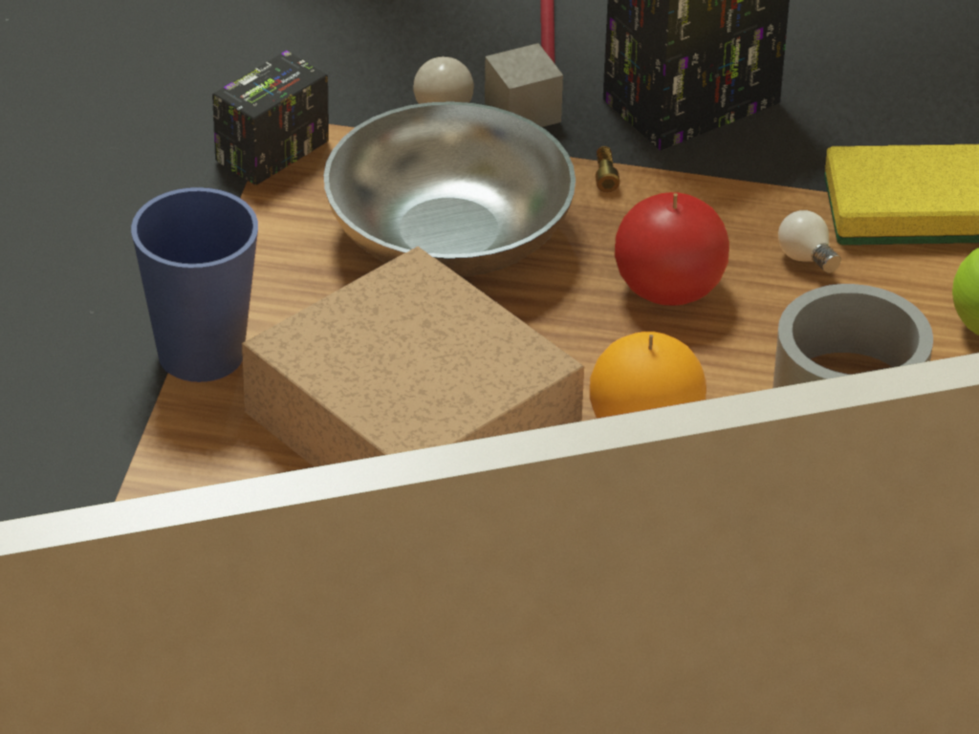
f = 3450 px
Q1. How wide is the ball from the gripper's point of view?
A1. 0.04 meters

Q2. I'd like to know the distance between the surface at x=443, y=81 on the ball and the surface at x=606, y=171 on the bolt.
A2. 0.13 meters

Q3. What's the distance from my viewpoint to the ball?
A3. 2.27 meters

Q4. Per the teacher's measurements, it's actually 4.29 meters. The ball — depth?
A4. 4.29 meters

